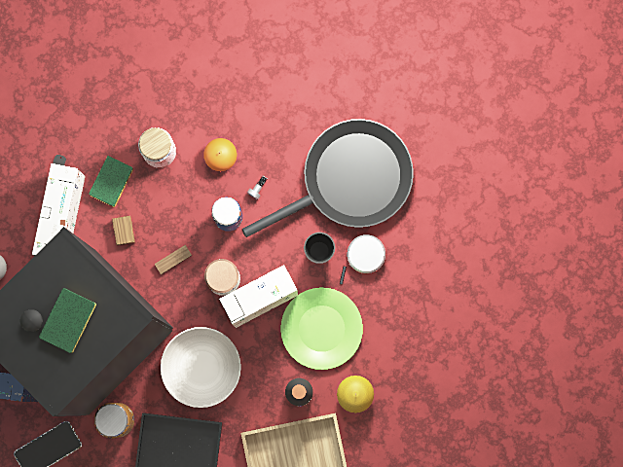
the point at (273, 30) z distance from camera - 4.65 m.
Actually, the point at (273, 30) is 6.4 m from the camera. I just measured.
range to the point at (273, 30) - 6.4 m.
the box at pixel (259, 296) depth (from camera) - 6.04 m.
